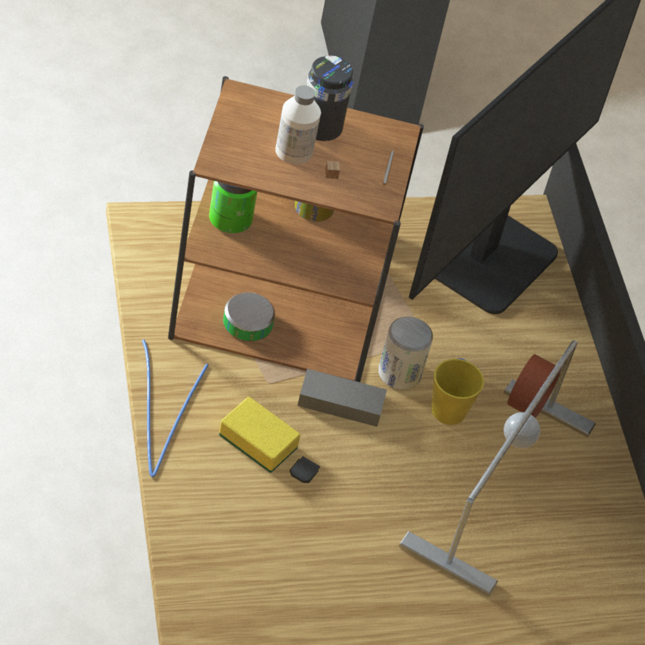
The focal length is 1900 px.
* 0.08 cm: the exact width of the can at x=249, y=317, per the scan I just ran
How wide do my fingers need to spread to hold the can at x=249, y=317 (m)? About 0.08 m, going by the photo. Is 0.08 cm a typo?
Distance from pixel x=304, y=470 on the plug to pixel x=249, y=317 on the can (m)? 0.3 m
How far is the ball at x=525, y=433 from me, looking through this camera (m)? 2.94 m
